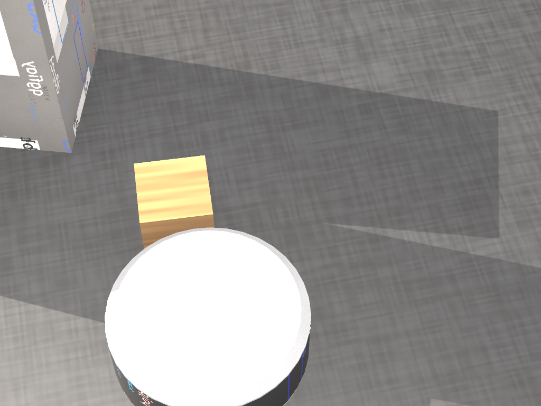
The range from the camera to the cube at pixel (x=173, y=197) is 491 millimeters.
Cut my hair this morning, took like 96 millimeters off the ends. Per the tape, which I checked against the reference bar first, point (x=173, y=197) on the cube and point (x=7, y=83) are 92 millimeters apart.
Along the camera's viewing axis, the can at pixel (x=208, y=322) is 452 millimeters out.
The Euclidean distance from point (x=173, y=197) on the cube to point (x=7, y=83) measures 92 millimeters.
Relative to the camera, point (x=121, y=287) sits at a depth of 461 millimeters.
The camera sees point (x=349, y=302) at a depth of 497 millimeters.
